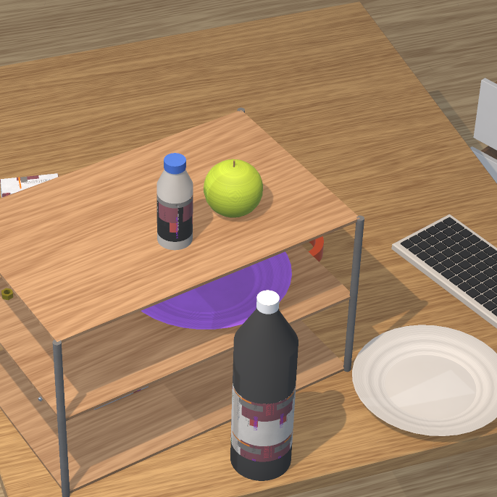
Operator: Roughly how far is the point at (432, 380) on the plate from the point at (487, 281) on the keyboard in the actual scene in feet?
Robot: 0.8 feet
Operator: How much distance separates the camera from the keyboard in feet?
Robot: 9.3 feet
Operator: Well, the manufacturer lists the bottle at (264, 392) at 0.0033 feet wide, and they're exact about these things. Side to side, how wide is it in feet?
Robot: I think there's been a mix-up: it looks like 0.3 feet, not 0.0033 feet.
